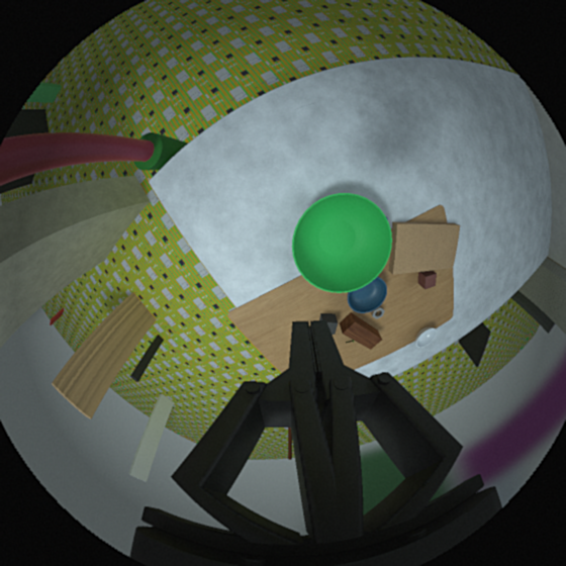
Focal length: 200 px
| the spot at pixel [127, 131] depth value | 27 inches |
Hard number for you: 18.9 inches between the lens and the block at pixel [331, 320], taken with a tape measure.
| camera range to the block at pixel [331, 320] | 18.9 inches |
